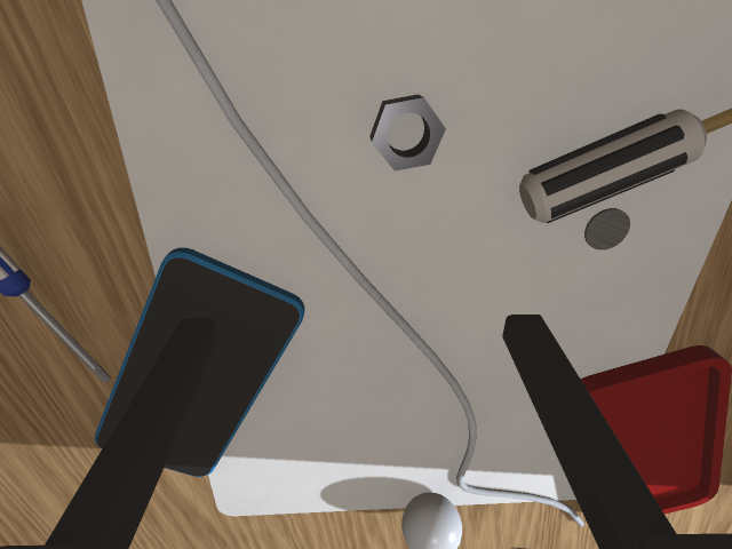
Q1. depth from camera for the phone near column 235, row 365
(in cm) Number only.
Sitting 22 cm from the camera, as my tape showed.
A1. 22

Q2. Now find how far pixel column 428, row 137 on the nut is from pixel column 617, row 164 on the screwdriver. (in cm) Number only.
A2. 7.5

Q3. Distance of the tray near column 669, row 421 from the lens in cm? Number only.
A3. 26.7

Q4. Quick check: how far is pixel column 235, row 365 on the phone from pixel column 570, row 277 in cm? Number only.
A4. 18

